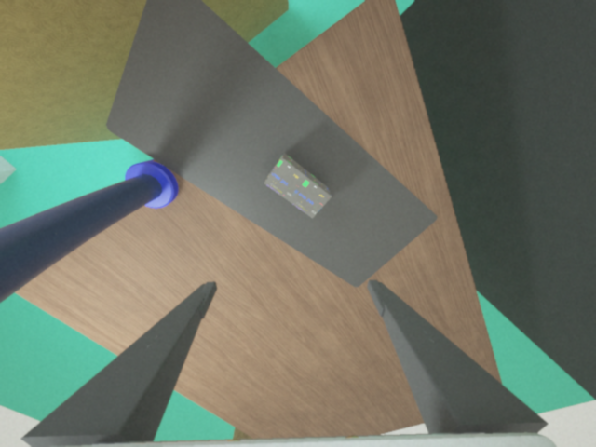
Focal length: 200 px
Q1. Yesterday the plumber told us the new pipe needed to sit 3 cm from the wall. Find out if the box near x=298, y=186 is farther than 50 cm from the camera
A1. No.

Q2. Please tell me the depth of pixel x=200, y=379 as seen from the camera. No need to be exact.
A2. 72 cm.

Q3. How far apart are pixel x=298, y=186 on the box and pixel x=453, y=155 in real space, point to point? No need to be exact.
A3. 75 cm.

